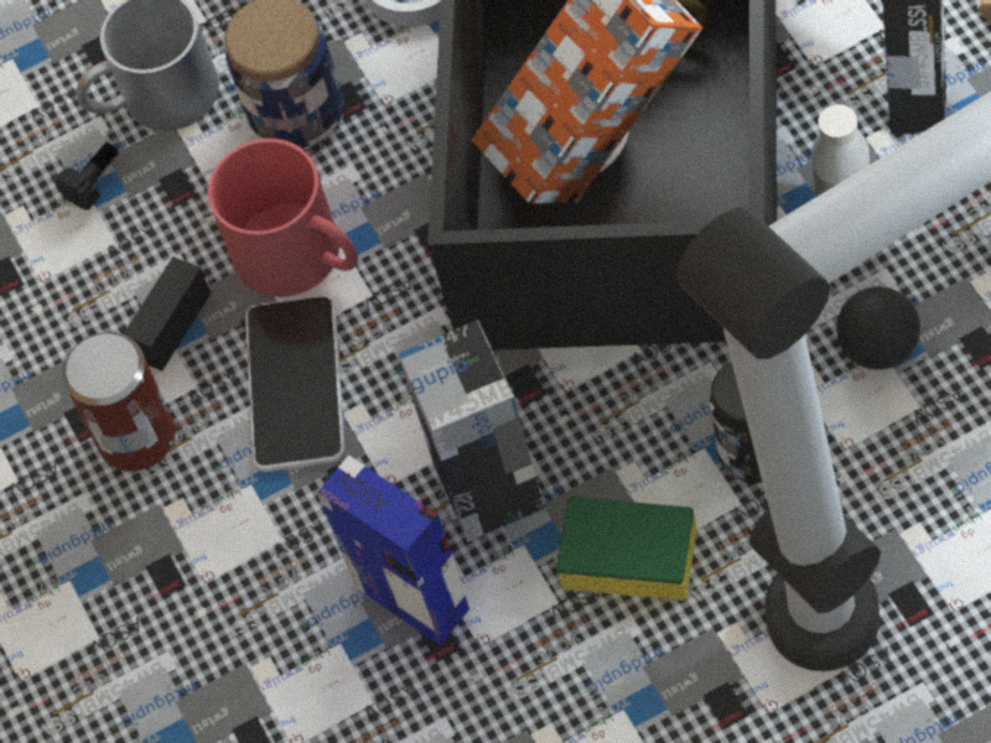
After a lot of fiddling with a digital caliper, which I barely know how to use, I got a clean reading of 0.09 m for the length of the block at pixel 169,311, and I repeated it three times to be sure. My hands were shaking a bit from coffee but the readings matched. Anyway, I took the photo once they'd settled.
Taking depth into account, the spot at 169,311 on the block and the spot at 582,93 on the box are 0.41 m apart.
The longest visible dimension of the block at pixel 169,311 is 0.09 m.
